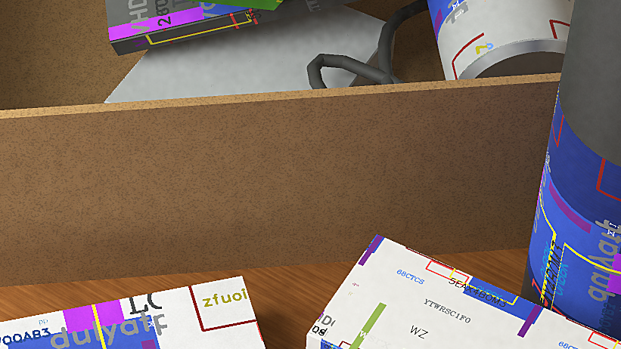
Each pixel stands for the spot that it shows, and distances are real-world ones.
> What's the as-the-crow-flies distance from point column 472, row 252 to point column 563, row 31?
11.9 cm.
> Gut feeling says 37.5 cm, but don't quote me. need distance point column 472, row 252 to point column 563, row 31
11.9 cm.
